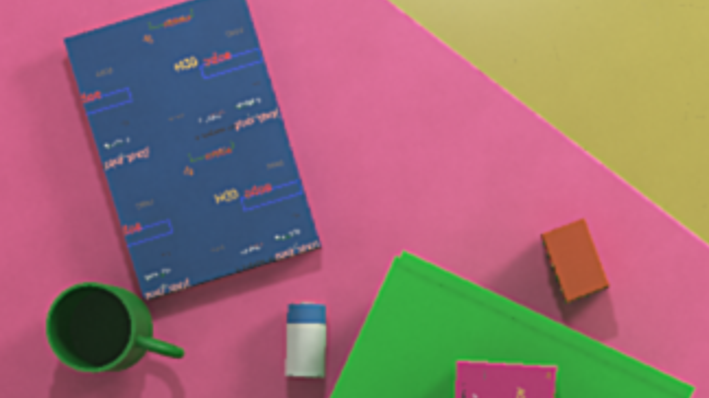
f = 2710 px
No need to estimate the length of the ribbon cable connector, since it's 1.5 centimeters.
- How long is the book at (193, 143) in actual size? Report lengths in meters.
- Along its longest axis, the book at (193, 143) measures 0.23 m.
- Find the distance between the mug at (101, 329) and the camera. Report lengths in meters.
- The z-distance from the camera to the mug at (101, 329) is 2.3 m.
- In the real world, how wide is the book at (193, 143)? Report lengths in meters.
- For the book at (193, 143), the width is 0.16 m.
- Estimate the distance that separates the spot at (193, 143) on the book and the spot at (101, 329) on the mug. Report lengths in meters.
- A straight line from the spot at (193, 143) on the book to the spot at (101, 329) on the mug would be 0.18 m long.
